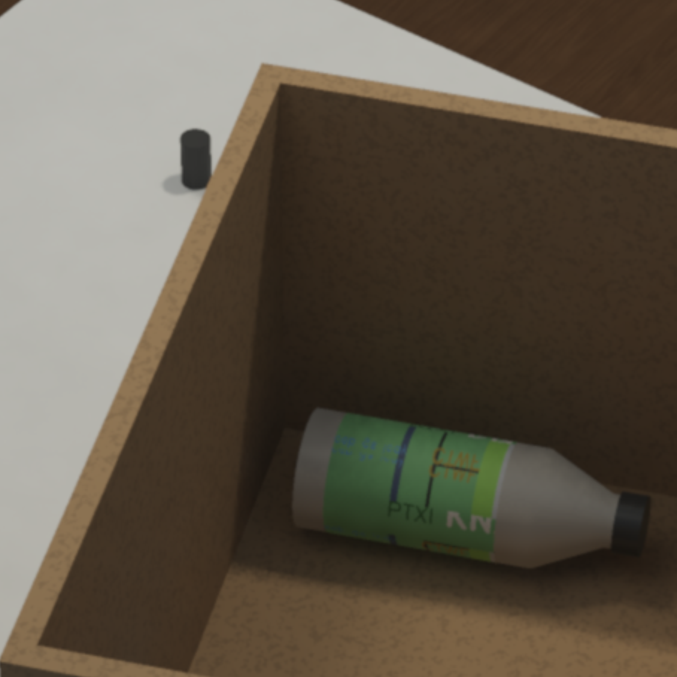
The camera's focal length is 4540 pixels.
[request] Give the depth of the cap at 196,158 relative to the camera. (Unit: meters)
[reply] 2.37m
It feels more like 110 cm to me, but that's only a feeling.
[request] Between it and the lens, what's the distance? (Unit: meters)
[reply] 2.37m
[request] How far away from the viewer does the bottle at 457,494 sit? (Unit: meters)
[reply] 2.14m
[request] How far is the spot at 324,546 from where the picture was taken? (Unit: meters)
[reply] 2.18m
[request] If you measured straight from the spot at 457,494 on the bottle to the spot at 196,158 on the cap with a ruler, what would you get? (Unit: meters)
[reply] 0.32m
